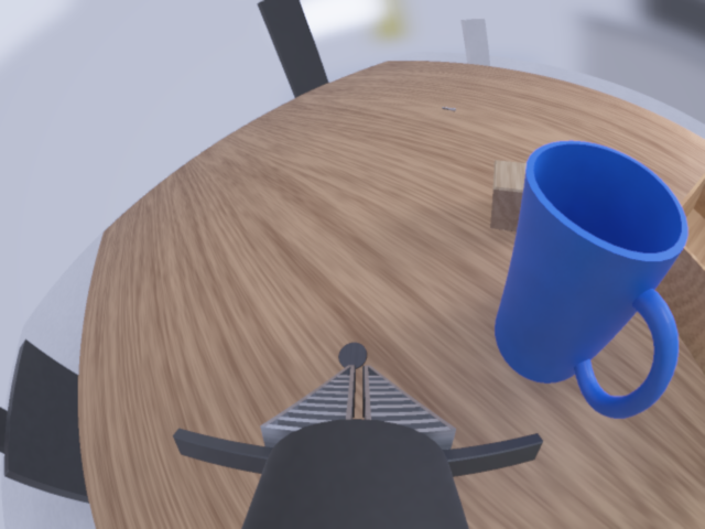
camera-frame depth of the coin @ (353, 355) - 0.178 m
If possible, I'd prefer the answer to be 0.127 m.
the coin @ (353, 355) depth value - 0.178 m
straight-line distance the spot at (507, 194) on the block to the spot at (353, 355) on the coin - 0.157 m
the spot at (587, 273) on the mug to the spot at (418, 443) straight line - 0.071 m
